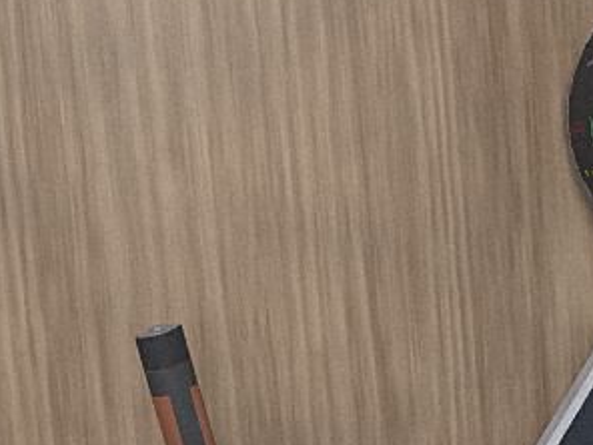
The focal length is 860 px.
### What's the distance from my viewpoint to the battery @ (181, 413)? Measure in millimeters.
244

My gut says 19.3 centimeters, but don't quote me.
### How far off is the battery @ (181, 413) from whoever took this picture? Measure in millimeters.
244

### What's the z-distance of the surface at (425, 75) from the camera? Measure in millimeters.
264

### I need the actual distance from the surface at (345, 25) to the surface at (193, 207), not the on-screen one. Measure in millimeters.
70

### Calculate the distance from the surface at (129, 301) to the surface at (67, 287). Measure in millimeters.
19

